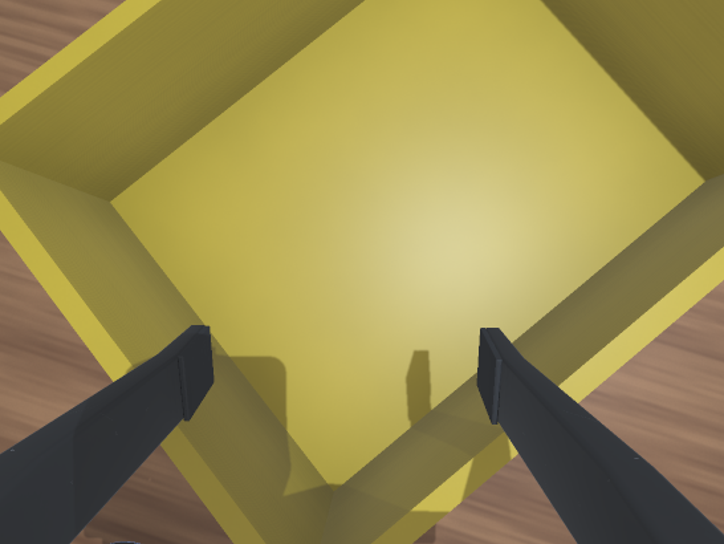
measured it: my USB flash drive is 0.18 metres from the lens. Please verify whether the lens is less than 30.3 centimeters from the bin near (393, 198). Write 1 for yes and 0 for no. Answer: 1
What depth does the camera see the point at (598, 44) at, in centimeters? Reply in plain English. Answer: It's about 24.1 centimeters away.
